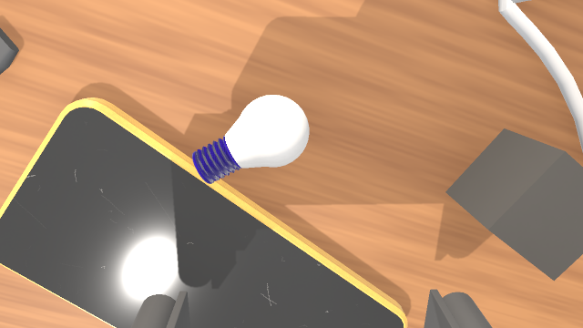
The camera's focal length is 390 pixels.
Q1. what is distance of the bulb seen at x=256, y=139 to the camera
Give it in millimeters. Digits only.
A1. 111

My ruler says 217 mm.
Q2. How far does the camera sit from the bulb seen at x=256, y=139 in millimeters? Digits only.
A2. 217

